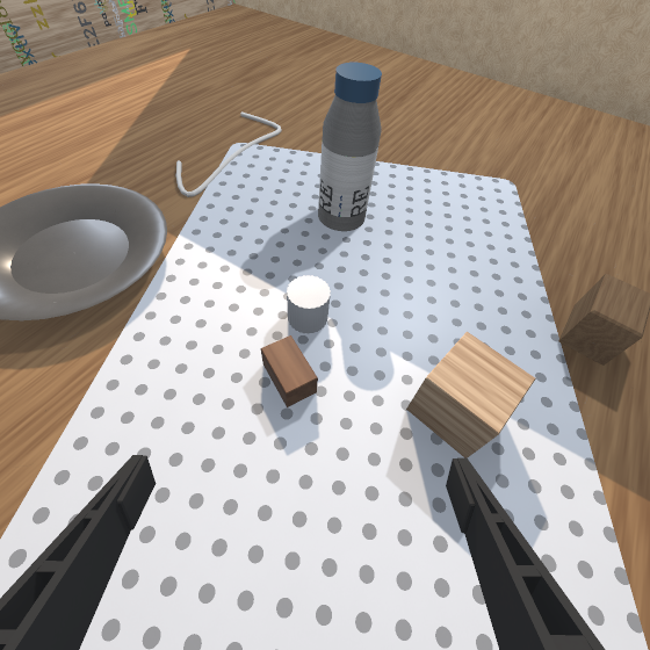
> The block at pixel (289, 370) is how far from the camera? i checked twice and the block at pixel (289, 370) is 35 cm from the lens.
It's 35 cm away.
